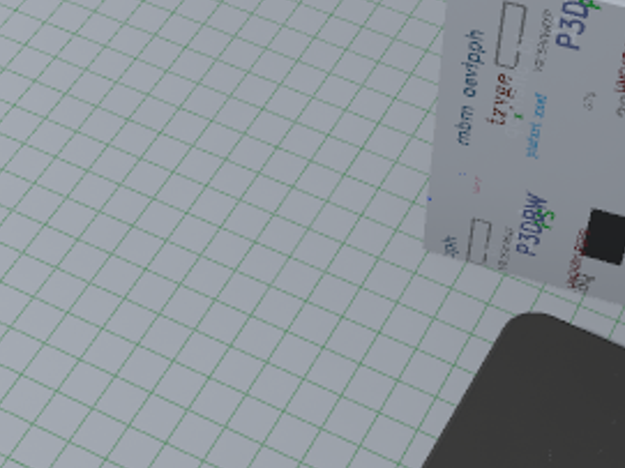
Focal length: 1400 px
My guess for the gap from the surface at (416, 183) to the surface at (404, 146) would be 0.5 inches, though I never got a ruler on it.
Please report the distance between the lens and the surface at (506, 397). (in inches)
The distance between the lens and the surface at (506, 397) is 14.4 inches.
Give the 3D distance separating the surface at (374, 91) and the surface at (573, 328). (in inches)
The segment joining the surface at (374, 91) and the surface at (573, 328) has a length of 4.2 inches.
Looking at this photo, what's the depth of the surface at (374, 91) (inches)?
In camera coordinates, the surface at (374, 91) has a depth of 17.4 inches.
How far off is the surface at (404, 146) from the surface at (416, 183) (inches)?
From the surface at (416, 183) to the surface at (404, 146) it is 0.6 inches.
